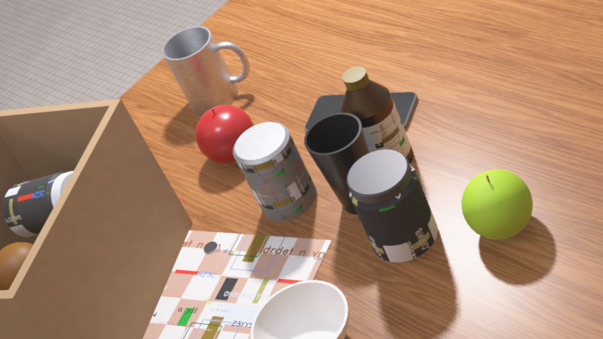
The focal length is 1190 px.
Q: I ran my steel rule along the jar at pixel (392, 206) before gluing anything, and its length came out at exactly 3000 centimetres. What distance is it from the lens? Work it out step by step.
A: 3000 centimetres can't be right, so I'll go by the picture.
True size ≈ 13.1 cm
Endpoints: (369, 153), (414, 257)
Size in the image = √((414 - 369)² + (257 - 153)²) = 113 px
Distance from the camera = focal length × true size / size in the image = 1190 × 13.1 / 113 = 138.0 cm
